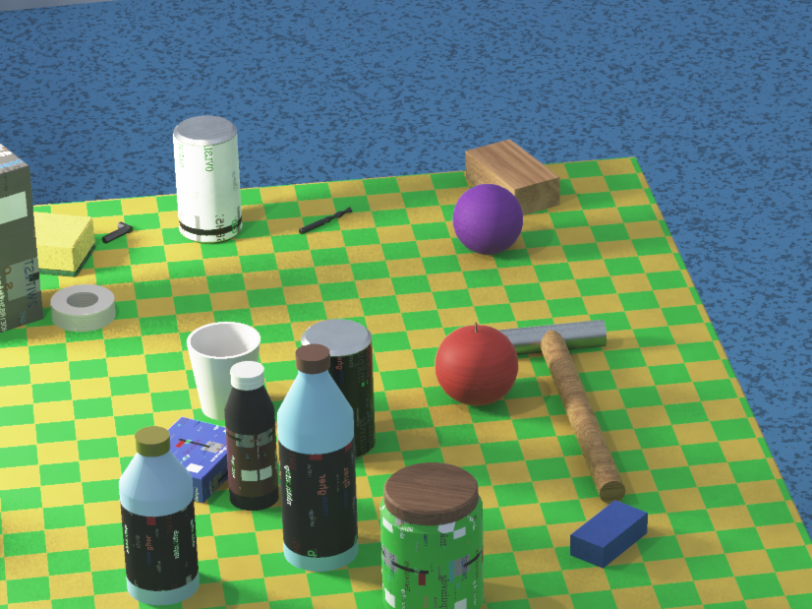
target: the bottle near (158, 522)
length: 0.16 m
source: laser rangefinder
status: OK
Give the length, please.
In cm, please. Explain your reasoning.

Actual size = 16.0 cm (your figure)
So the length is 16.0 cm.
